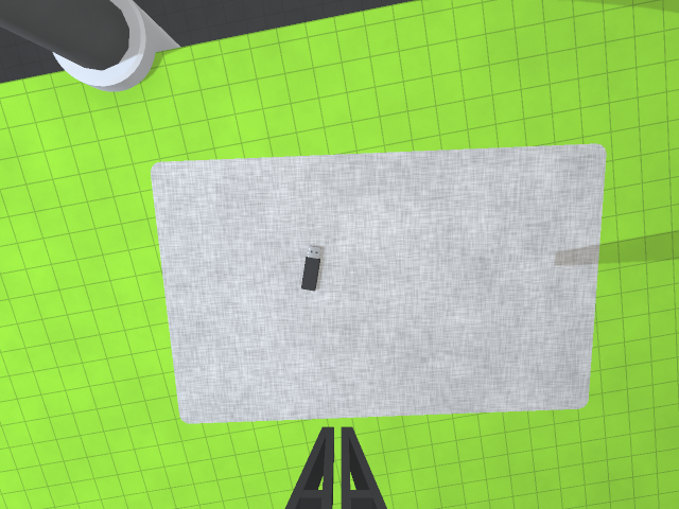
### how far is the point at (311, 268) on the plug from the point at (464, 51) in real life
26.1 centimeters

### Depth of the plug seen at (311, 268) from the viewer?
36.5 centimeters

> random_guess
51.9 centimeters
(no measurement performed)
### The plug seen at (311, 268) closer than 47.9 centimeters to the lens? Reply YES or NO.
YES

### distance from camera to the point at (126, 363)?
38.9 centimeters

